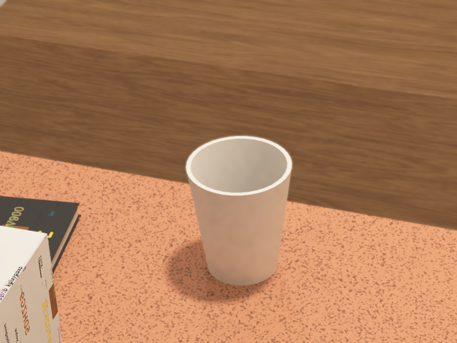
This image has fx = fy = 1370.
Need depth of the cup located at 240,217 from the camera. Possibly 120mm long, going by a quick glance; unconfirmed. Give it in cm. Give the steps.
Actual size ≈ 10.2 cm
Edge pixels: (222, 281), (243, 136)
Size in the image = √((243 - 222)² + (281 - 136)²) = 147 px
Distance = focal length · actual size / size in the image = 1370 · 10.2 / 147 = 95.1 cm
